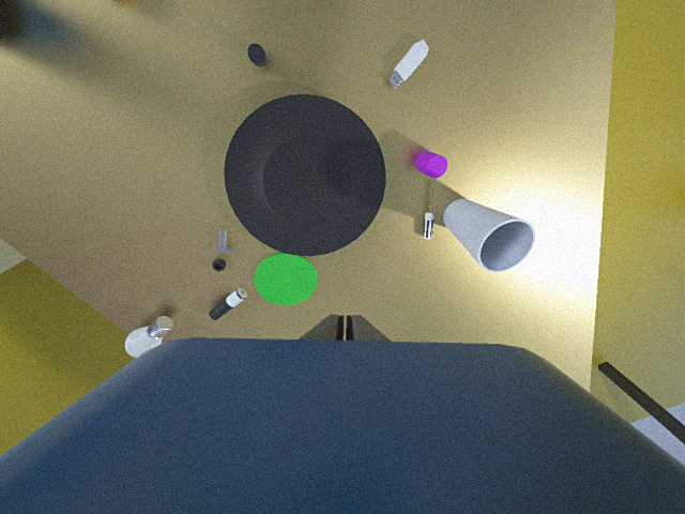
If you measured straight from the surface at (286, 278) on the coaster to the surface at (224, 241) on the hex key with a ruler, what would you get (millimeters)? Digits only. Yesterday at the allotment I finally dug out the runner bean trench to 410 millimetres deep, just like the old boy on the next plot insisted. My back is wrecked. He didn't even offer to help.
107

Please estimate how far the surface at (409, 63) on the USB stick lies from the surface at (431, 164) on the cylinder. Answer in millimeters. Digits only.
114

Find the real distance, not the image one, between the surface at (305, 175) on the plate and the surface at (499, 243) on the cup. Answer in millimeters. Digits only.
280

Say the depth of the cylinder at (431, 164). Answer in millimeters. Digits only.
343

